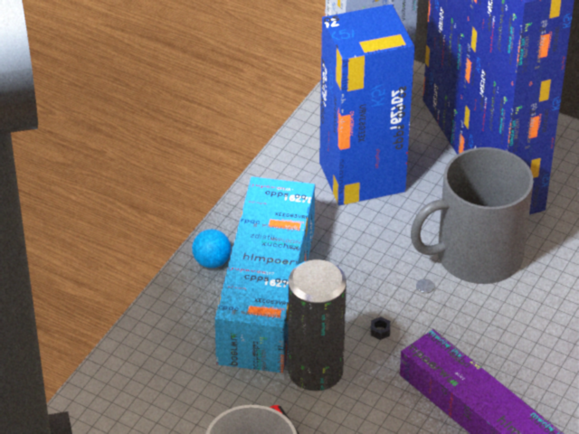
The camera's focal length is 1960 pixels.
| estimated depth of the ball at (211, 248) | 195 centimeters |
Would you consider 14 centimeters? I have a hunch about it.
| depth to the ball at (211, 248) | 195 centimeters |
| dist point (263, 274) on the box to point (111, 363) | 17 centimeters |
